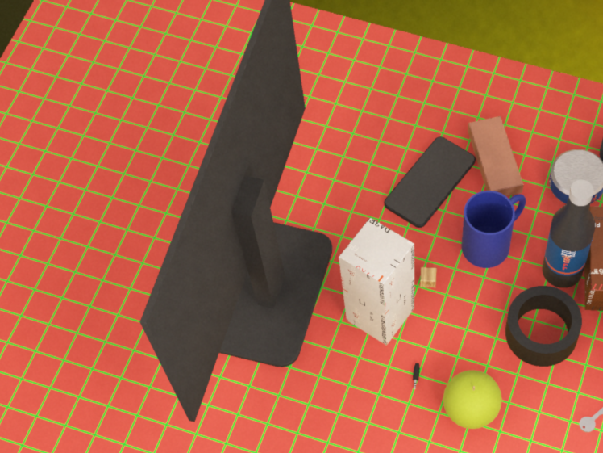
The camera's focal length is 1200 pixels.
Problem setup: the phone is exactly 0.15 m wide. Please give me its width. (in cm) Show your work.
Real size ≈ 15.0 cm (as stated)
There's nothing to calculate: the width is 15.0 cm.
